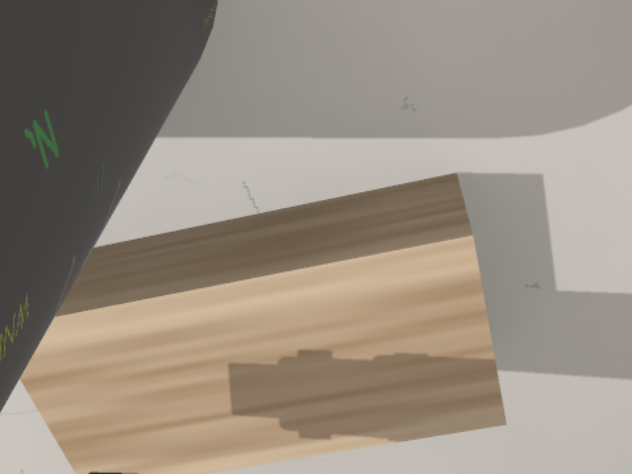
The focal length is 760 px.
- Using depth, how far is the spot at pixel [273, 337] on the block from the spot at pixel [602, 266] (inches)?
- 2.6 inches
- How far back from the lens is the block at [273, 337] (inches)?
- 5.2 inches
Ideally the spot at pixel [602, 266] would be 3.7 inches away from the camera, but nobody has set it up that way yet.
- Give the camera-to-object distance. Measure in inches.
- 5.8 inches
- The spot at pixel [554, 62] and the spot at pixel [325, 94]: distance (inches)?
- 1.5 inches
